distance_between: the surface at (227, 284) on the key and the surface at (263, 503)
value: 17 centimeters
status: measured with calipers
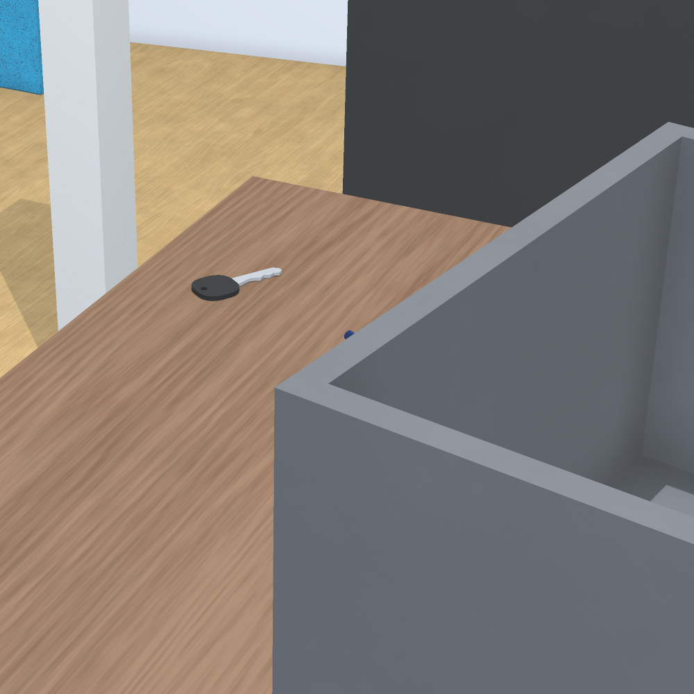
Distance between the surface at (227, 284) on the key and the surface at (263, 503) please 17 centimeters
